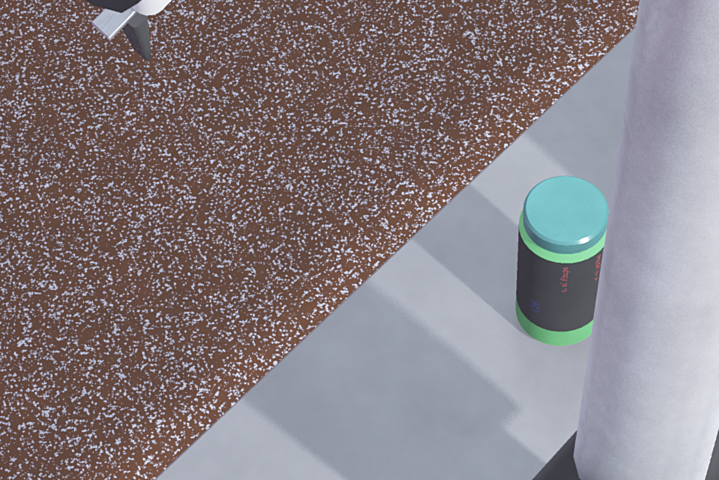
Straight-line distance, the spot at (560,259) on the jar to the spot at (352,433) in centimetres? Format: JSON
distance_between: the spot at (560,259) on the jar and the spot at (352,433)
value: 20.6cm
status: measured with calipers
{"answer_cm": 20.6}
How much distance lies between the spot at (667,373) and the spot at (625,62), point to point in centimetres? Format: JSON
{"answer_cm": 64.3}
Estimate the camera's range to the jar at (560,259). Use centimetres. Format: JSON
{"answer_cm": 144.4}
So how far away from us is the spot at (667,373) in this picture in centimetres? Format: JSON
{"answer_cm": 109.2}
